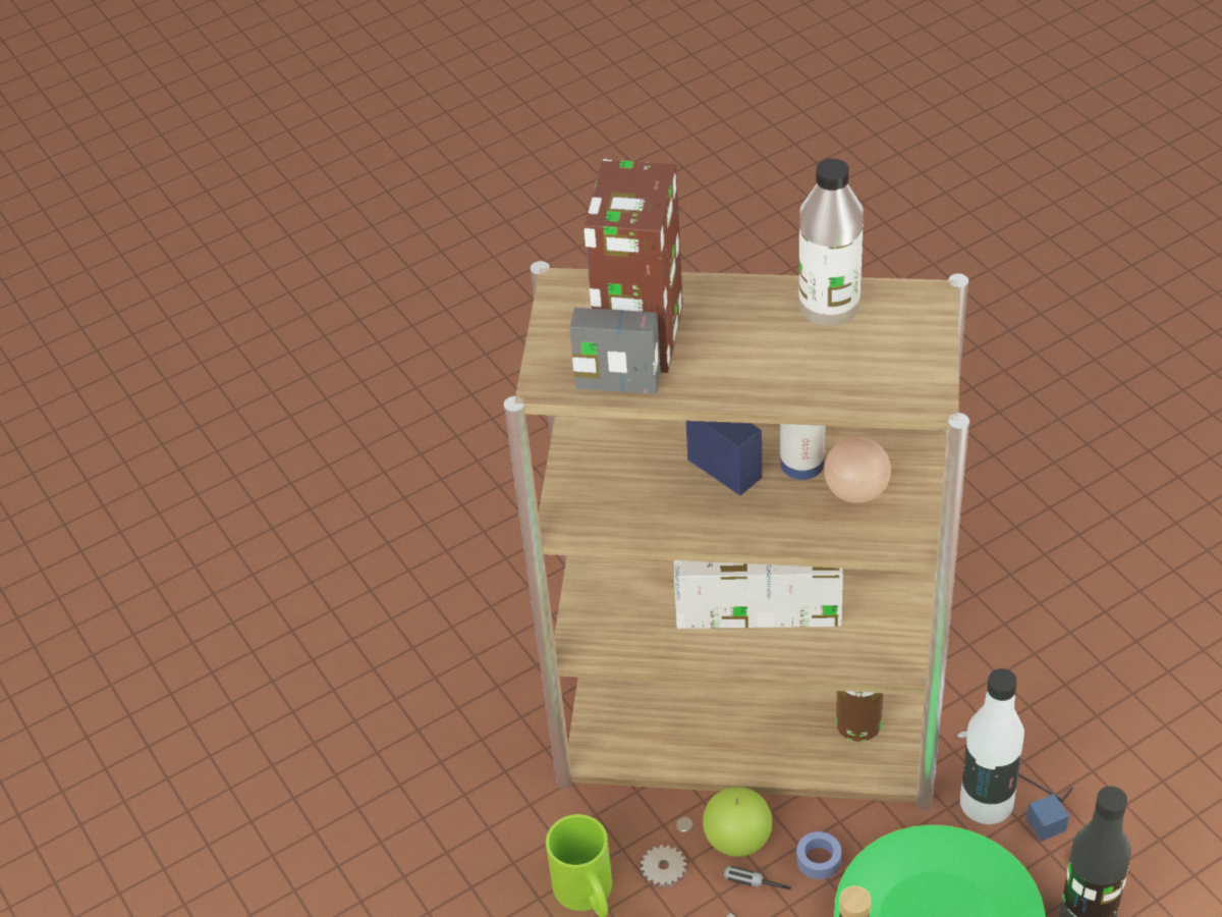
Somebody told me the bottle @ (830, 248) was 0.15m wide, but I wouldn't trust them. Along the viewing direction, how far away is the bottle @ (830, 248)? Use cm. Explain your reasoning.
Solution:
Actual size ≈ 5.7 cm
Endpoints: (799, 241), (862, 241)
Size in pixels = 862 − 799 = 63 px
Focal length ≈ 2130 px
Depth = focal length × actual size ÷ size in pixels = 2130 × 5.7 ÷ 63 = 192.7 cm
